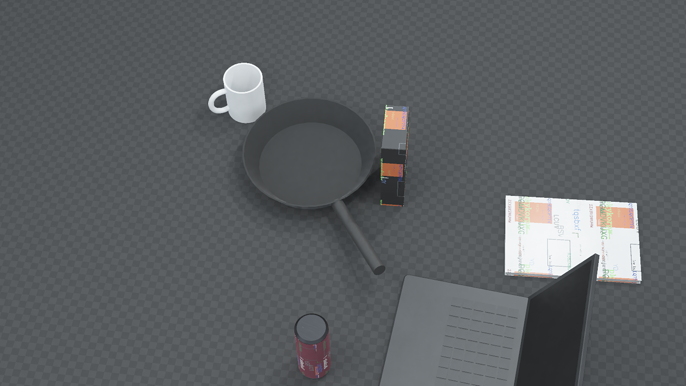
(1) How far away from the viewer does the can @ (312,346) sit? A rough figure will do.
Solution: 1.8 m
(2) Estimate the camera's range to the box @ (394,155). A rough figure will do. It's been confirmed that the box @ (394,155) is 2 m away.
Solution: 2 m
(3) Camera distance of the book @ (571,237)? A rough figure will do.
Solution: 2.1 m
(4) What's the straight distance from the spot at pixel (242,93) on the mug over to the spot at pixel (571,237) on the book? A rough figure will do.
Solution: 0.7 m
